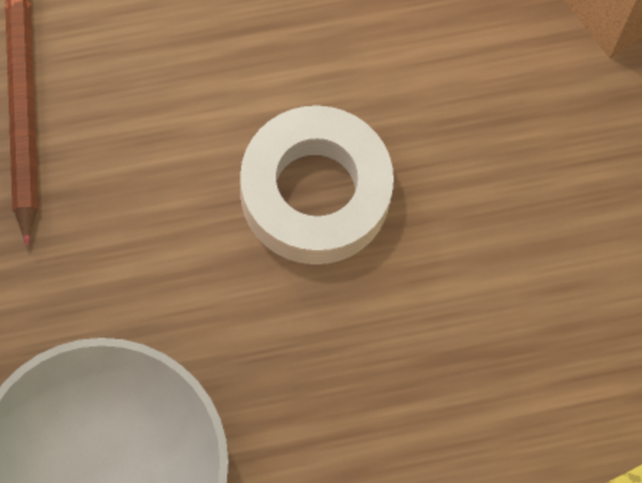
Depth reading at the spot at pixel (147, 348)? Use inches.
29.3

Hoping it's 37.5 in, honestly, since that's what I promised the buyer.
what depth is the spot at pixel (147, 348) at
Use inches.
29.3

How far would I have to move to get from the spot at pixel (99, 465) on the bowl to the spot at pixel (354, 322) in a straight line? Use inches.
4.4

